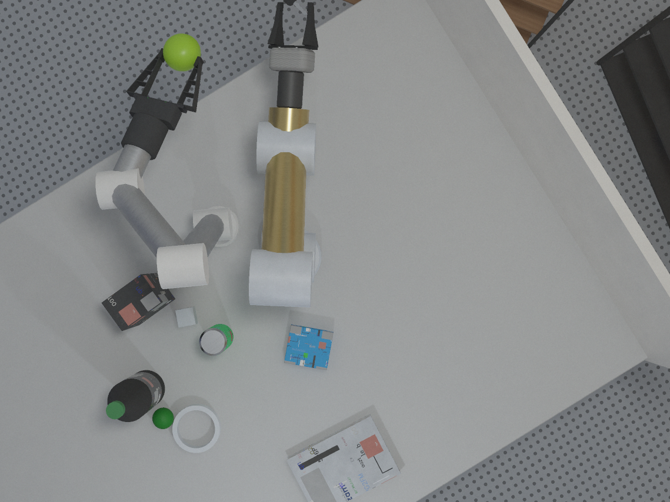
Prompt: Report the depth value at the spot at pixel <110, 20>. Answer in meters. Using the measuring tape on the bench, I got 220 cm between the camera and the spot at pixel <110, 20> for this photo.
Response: 2.2m

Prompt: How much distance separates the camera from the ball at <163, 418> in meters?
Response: 1.63m

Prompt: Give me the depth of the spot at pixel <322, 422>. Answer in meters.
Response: 1.67m

